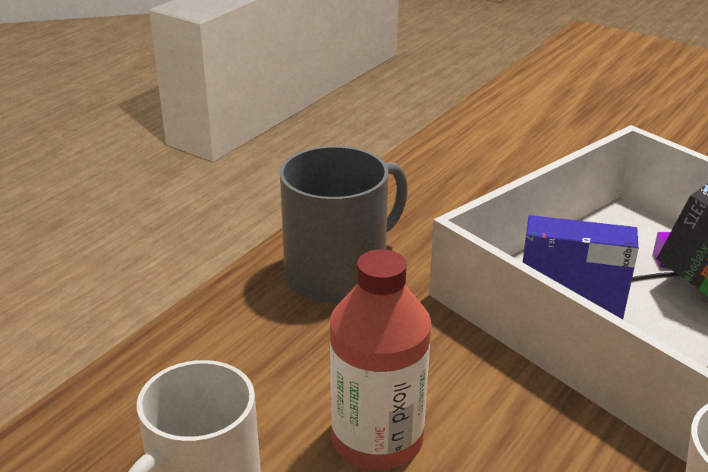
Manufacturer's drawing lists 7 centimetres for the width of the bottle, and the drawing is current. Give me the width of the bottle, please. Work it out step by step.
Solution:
Real span = 7.0 cm (from the question)
So the width is 7.0 cm.
